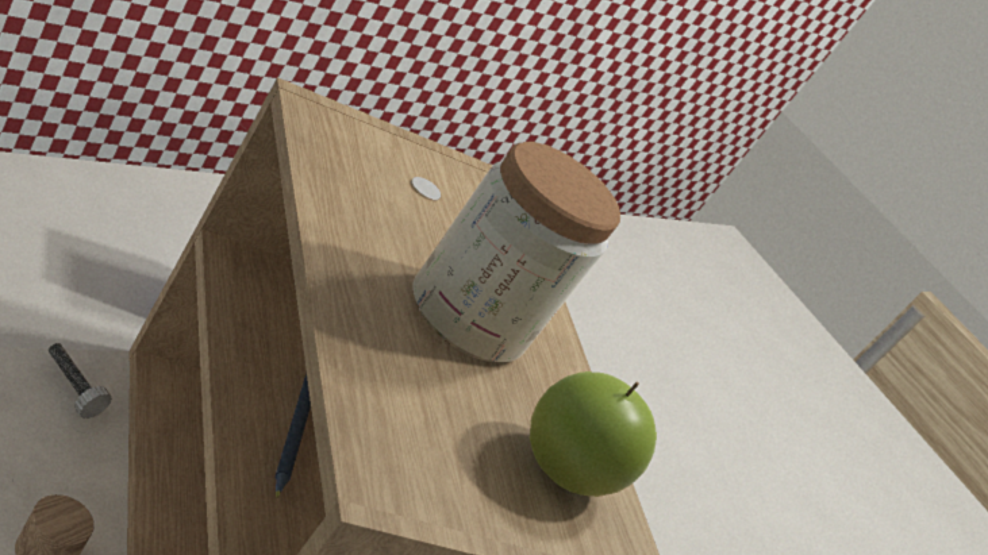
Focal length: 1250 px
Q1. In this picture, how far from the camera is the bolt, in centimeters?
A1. 97.5 centimeters.

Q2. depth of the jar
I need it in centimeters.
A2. 72.6 centimeters.

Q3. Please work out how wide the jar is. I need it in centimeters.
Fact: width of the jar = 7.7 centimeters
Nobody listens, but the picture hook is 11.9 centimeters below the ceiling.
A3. 7.7 centimeters.

